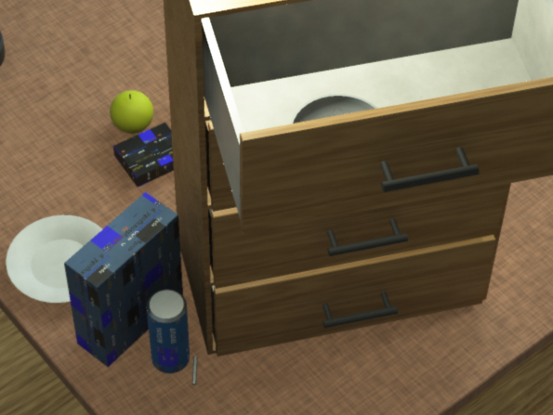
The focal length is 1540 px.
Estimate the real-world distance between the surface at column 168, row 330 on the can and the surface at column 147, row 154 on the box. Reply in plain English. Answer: It comes to 1.3 ft.
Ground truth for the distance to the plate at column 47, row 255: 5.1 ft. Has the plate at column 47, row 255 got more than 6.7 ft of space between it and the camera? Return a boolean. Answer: false
